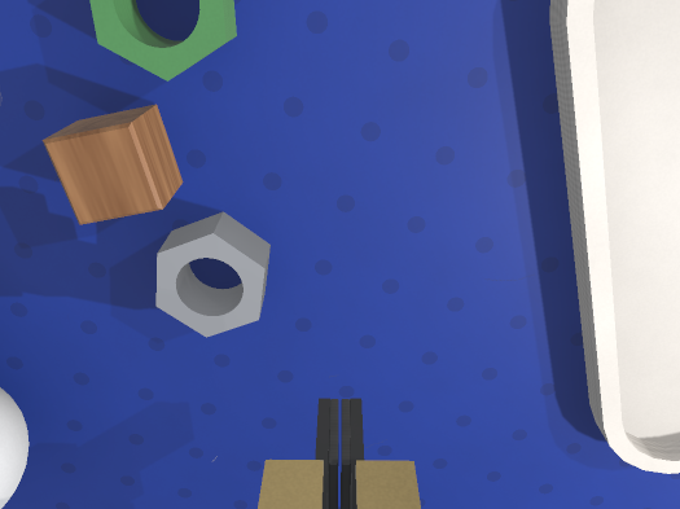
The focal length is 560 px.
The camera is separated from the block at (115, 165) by 145 mm.
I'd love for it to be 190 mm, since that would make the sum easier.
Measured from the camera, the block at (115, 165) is 145 mm away.
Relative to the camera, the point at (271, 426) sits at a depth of 218 mm.
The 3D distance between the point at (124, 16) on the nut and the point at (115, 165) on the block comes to 37 mm.
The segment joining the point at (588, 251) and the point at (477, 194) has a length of 38 mm.
